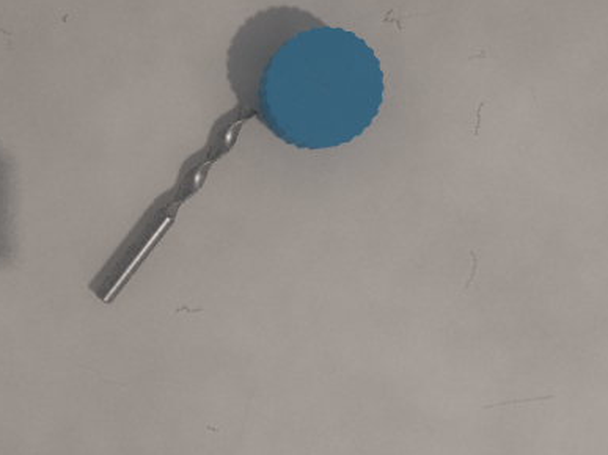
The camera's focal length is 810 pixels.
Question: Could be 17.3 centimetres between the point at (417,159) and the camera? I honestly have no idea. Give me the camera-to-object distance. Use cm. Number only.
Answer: 22.6

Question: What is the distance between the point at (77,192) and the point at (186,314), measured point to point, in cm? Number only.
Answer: 4.4

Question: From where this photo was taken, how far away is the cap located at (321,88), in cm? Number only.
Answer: 20.4

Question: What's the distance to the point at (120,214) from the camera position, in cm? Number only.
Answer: 21.2

